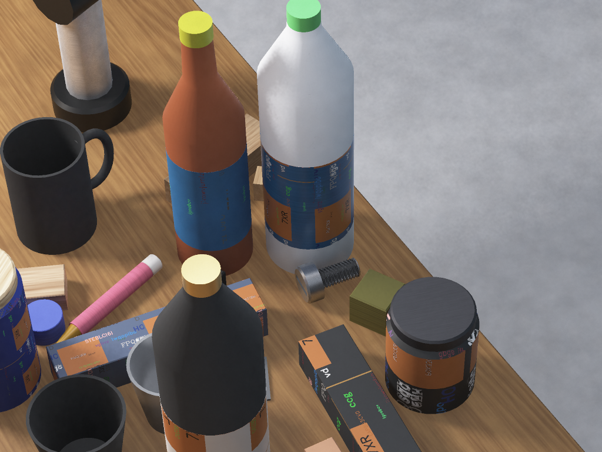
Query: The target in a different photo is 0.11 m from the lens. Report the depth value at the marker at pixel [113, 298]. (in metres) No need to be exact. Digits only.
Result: 1.7
